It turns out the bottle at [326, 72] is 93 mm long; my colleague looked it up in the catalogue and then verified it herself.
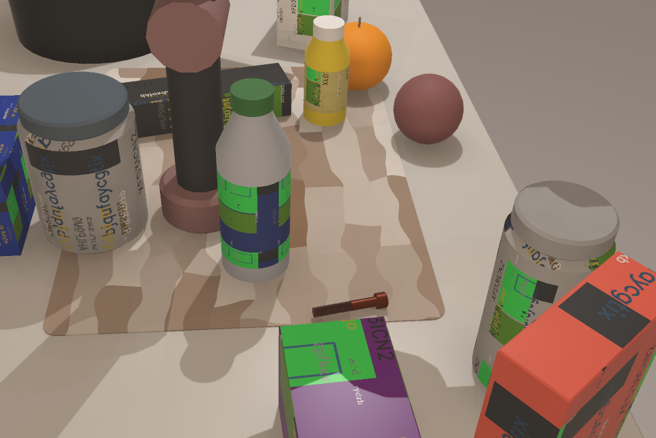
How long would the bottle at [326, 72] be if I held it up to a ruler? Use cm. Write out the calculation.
Physical size = 9.3 cm (your figure)
No estimate is needed, so the answer is 9.3 cm.
